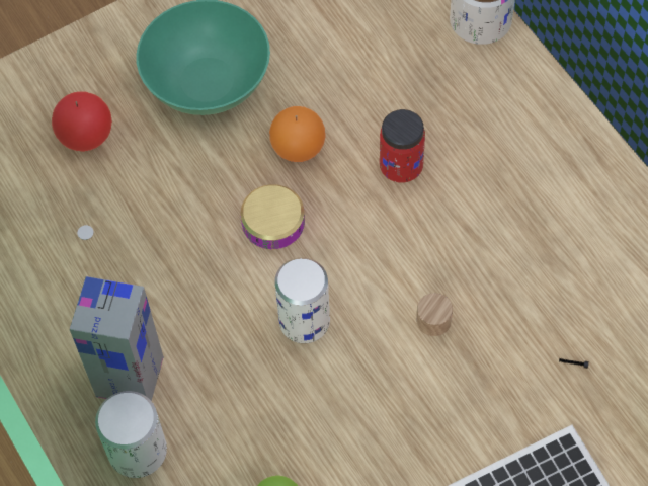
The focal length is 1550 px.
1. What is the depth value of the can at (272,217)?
Roughly 2.06 m from the viewpoint.
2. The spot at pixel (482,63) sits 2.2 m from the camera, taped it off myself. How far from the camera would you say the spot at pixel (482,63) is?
The camera is 2.2 m from the spot at pixel (482,63).
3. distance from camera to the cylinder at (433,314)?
It's 1.98 m away.
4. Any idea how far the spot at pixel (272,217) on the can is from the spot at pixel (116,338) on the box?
I get 0.35 m.
